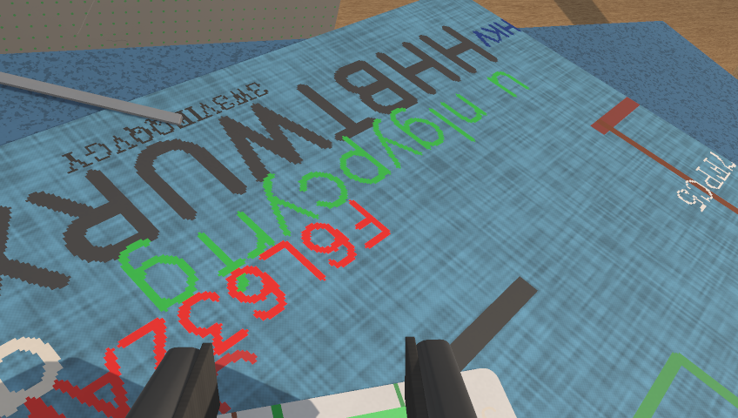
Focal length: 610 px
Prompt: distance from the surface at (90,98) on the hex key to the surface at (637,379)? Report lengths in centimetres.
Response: 16.6 centimeters

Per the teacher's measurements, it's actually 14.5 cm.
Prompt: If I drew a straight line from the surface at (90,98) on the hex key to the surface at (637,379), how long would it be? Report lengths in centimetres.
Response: 14.5 centimeters

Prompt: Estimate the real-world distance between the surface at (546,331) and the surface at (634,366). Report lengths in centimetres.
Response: 2.1 centimeters

